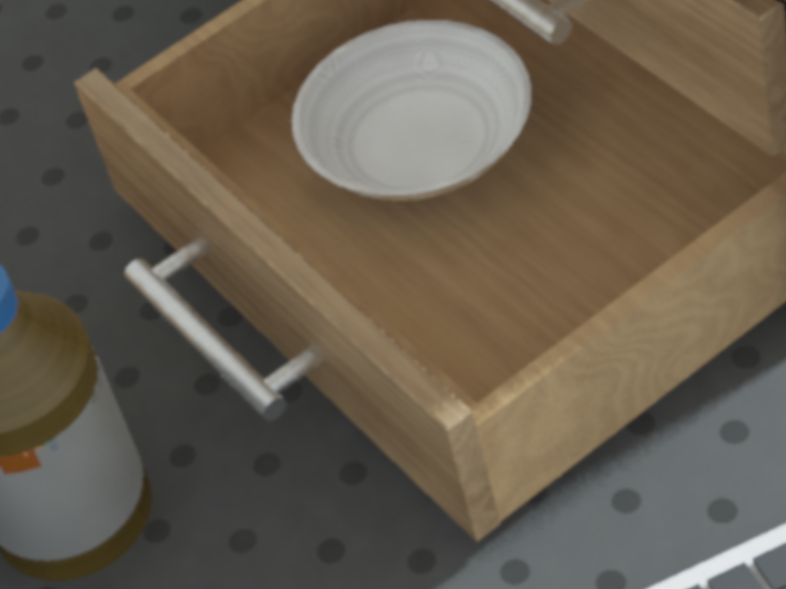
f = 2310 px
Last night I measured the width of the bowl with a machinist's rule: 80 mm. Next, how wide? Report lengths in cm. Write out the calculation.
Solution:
True size ≈ 8.0 cm (your figure)
Answer: 8.0 cm
